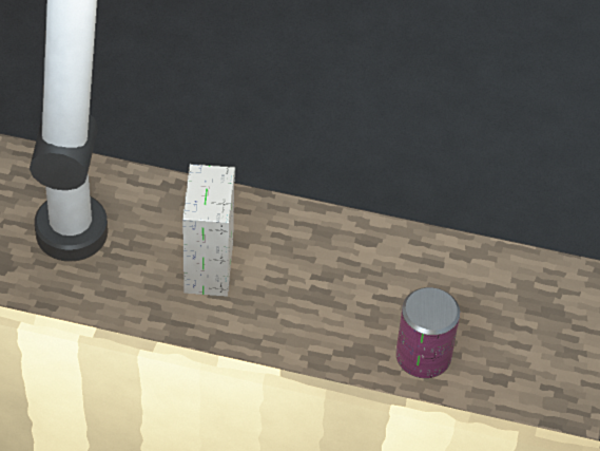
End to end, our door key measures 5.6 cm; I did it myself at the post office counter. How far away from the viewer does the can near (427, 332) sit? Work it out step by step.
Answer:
Real size: about 12.4 cm
Edges: (419, 377), (434, 288)
Size in pixels = sqrt((434 - 419)^2 + (377 - 288)^2) = 90 px
Focal length: about 1860 px
Depth = focal length * real size / size in pixels = 1860 * 12.4 / 90 = 256.3 cm
